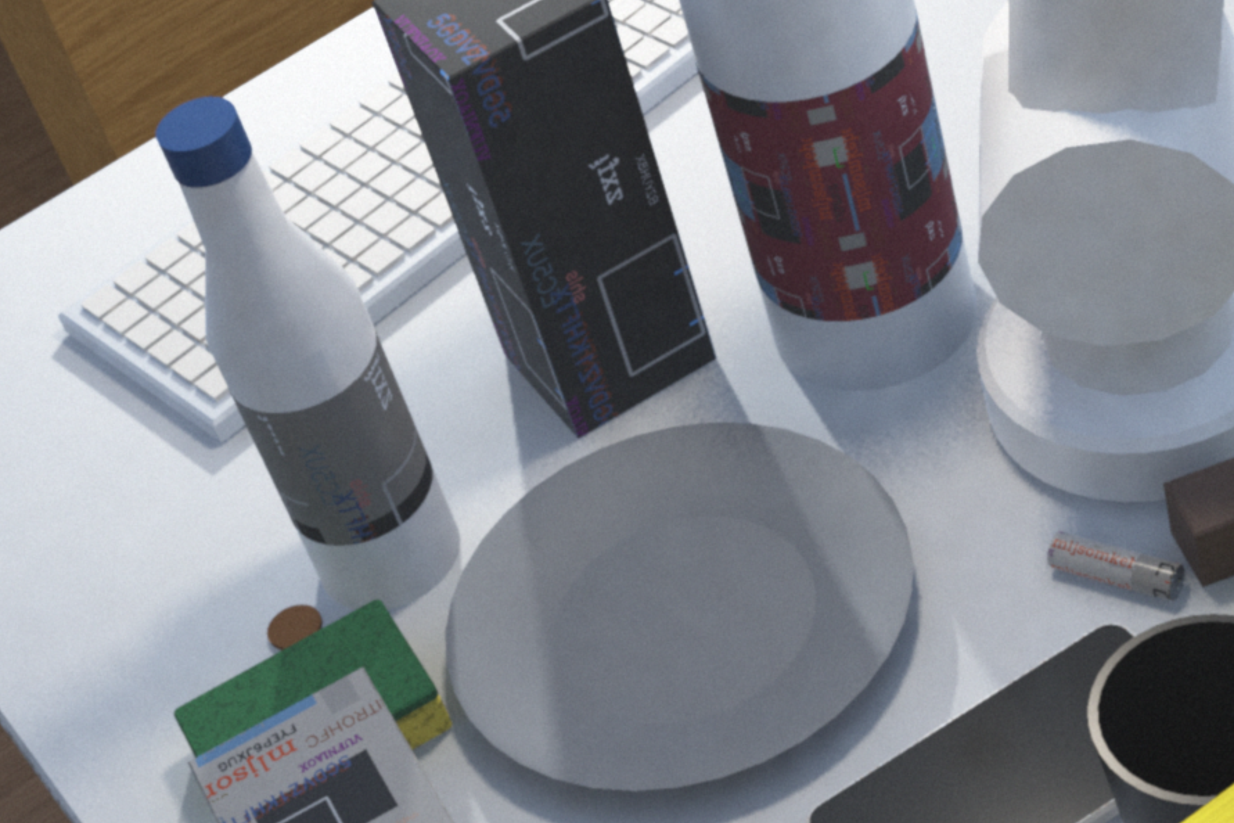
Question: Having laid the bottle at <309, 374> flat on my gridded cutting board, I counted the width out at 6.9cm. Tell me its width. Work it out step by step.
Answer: Actual size = 6.9 cm (from the question)
So the width is 6.9 cm.
